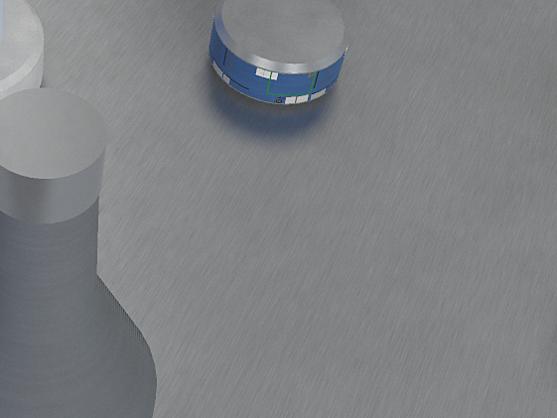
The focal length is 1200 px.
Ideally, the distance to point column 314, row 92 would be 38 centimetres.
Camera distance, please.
That's 73.4 centimetres.
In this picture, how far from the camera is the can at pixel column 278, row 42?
72.2 centimetres from the camera.
